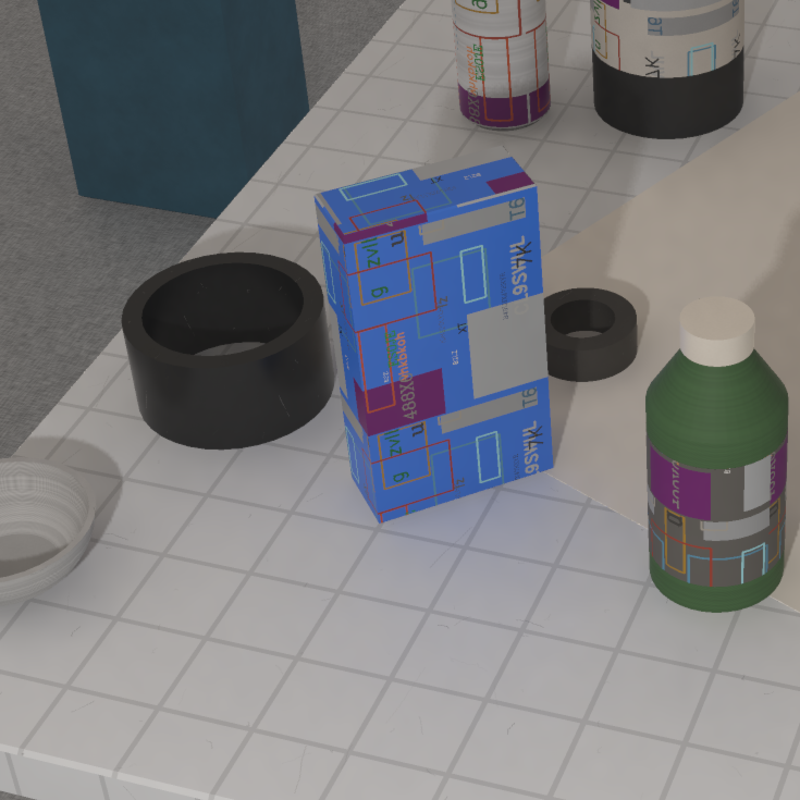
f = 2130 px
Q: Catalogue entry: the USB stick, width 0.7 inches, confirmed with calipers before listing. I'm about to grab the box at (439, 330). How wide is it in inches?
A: 3.6
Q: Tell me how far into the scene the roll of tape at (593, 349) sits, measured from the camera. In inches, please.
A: 40.3
